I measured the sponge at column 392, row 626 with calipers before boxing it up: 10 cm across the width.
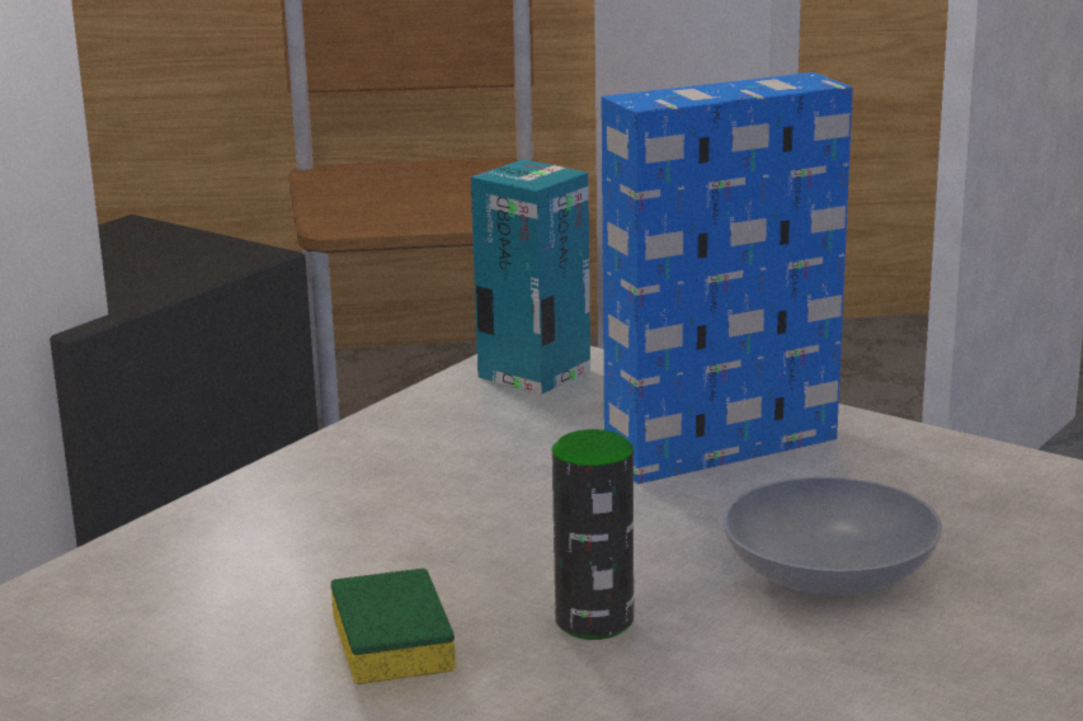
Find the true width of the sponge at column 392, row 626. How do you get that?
True size ≈ 10.0 cm, as given
There's nothing to calculate: the width is 10.0 cm.
